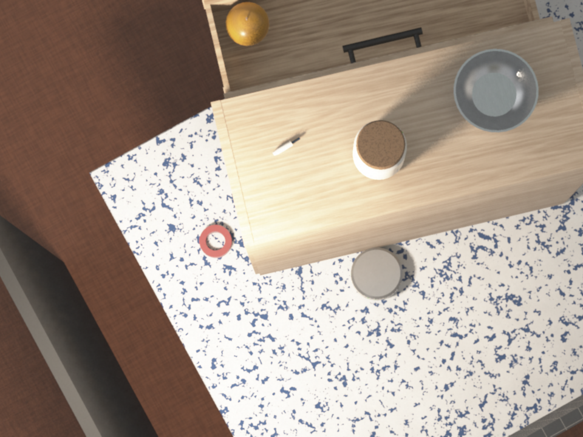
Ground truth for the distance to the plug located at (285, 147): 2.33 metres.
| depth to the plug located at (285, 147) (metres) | 2.33 |
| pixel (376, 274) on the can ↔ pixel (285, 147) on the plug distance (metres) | 0.39 |
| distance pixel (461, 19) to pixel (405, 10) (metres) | 0.07 |
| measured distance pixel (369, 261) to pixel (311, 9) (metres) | 0.37 |
